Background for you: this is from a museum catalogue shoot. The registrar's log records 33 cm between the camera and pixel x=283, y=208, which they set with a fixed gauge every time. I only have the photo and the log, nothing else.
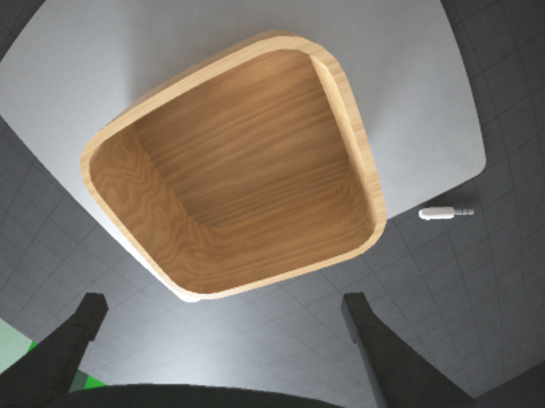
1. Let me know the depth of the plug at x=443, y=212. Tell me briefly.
The camera sees the plug at x=443, y=212 at a depth of 34 cm.
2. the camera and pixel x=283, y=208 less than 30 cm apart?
No.
